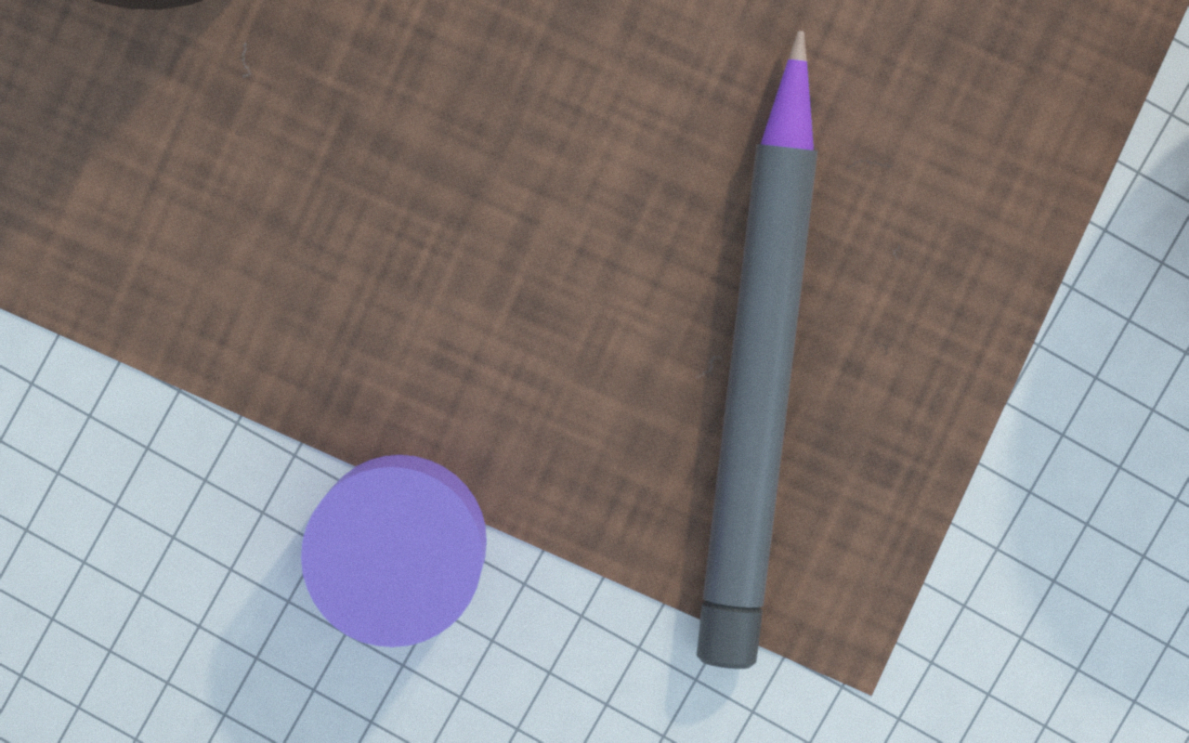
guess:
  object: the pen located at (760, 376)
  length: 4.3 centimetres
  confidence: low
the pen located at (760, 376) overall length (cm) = 11.1
